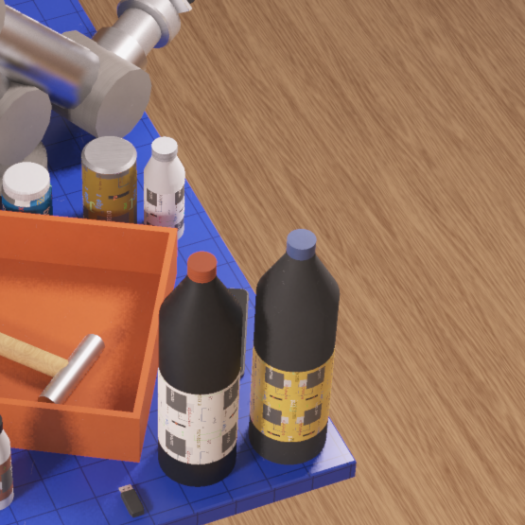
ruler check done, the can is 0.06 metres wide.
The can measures 0.06 metres across.
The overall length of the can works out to 0.09 metres.
